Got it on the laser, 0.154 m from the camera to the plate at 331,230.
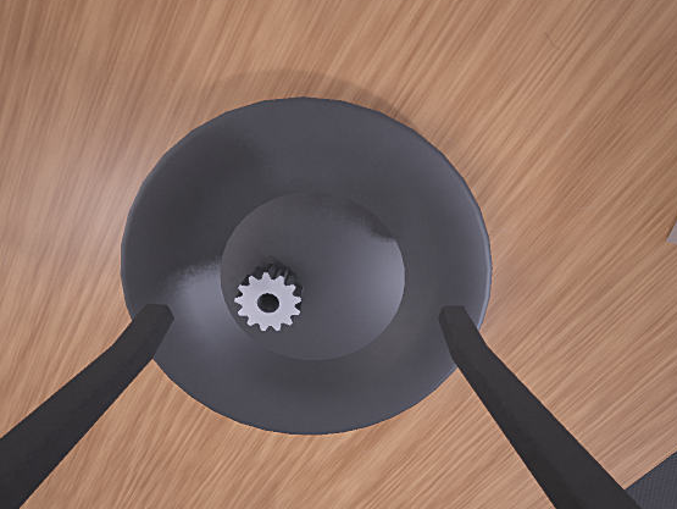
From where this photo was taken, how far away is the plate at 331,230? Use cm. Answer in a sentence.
The distance from the camera to the plate at 331,230 is 15.4 cm.
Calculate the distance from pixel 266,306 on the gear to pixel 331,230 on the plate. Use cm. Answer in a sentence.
Measured in 3D, the distance from pixel 266,306 on the gear to pixel 331,230 on the plate is 5.5 cm.
